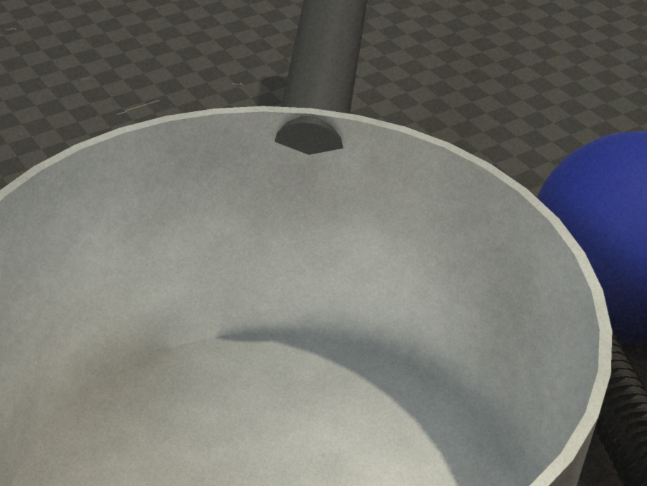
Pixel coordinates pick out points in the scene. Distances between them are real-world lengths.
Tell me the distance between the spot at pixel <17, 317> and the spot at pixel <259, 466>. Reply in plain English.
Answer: I'd say 8.8cm.
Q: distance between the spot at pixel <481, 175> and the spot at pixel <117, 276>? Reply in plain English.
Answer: About 12cm, straight-line.
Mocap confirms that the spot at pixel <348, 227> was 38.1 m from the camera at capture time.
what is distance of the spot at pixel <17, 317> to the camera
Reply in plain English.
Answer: 34.3cm from the camera.
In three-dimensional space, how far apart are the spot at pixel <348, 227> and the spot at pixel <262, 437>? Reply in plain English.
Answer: Roughly 7.3cm in a straight line.
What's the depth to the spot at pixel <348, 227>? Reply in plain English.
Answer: It looks closer to 38.1cm, so I'd double-check that 38.1 m.
